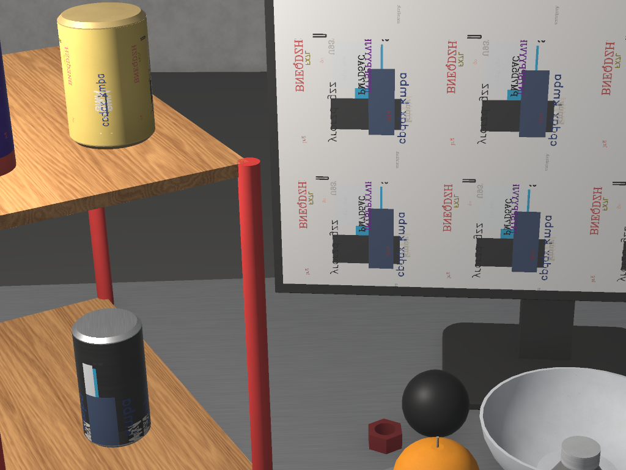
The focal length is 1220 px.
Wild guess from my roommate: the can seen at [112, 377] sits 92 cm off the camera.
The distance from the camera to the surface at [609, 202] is 122 cm.
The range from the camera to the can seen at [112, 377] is 114 cm.
